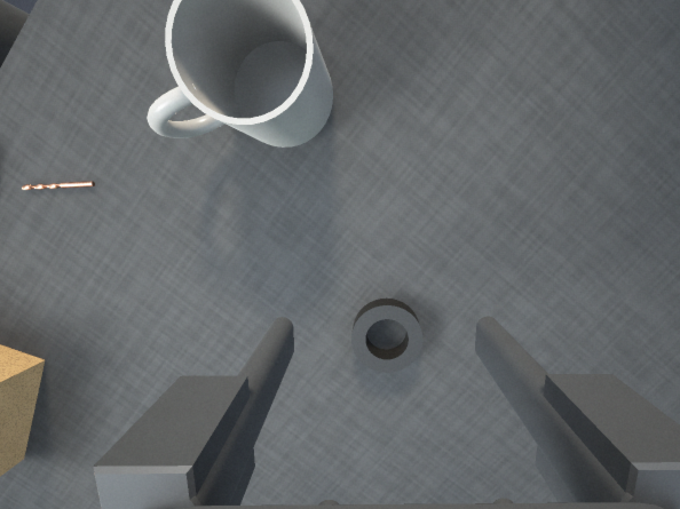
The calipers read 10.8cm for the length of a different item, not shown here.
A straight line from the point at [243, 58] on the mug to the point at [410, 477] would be 35.2cm long.
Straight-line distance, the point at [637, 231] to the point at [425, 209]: 15.8cm.
